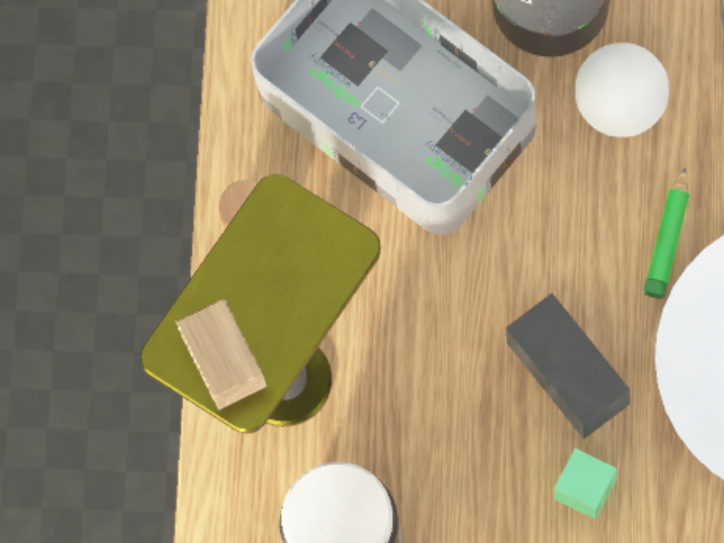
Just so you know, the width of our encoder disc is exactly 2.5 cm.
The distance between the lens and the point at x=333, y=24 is 261 cm.
